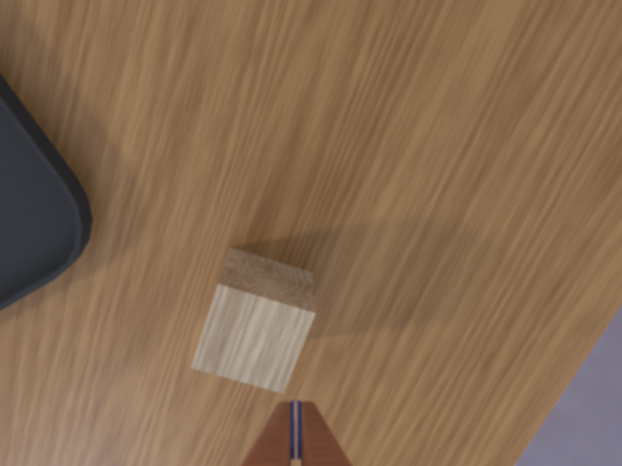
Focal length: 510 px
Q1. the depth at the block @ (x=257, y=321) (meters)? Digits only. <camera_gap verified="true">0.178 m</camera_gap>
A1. 0.178

